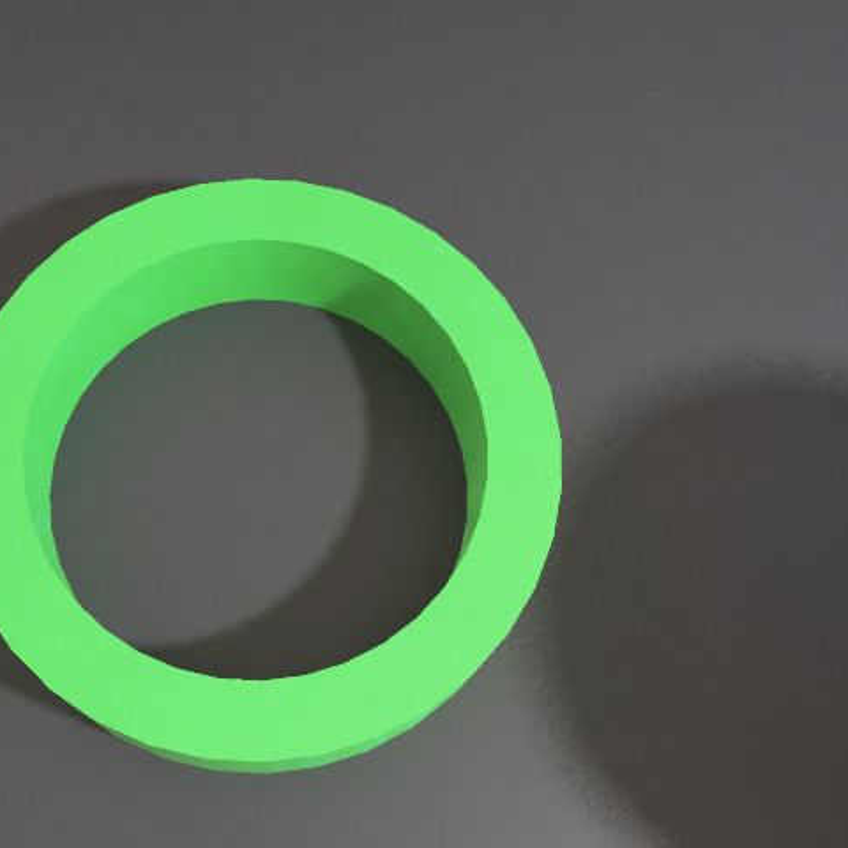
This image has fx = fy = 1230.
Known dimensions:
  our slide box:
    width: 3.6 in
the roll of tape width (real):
3.9 in
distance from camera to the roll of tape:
8.7 in
